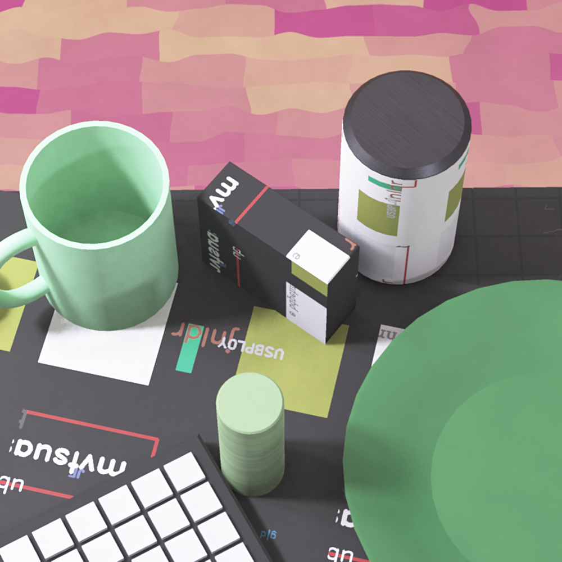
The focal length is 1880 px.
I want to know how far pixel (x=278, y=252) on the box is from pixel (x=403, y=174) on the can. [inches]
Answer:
3.2
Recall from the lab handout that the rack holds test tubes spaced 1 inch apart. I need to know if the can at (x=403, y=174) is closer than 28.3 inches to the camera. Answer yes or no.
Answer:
No.
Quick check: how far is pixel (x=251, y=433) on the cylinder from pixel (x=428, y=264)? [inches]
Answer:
6.8
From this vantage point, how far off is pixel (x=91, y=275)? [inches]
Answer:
38.5
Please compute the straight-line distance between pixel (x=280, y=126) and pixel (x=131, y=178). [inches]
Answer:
34.3
